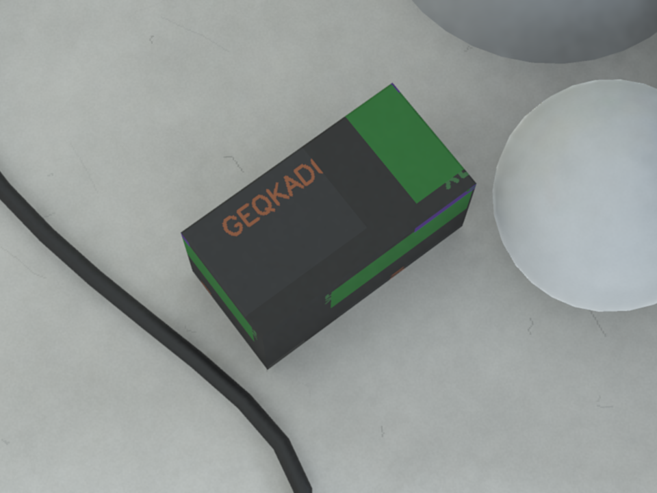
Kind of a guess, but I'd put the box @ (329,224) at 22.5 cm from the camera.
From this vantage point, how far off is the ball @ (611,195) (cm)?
Approximately 37.5 cm.
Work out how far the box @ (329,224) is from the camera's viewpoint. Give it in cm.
Approximately 39.6 cm.
